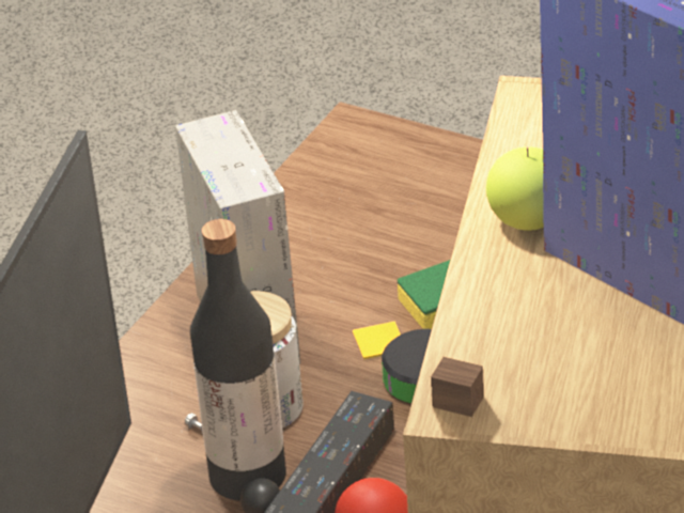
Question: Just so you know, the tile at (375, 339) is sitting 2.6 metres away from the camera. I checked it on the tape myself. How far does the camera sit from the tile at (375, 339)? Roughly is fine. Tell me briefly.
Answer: Using the given value, 2.6 metres.

